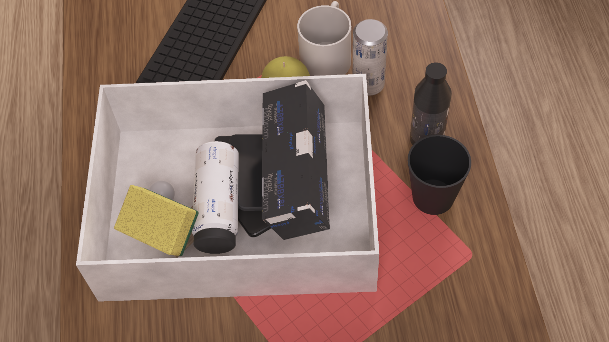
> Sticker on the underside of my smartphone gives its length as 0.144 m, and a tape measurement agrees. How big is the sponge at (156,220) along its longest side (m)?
0.107
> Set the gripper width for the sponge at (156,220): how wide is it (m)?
0.069
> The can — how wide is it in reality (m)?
0.052
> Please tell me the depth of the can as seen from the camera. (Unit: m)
1.312
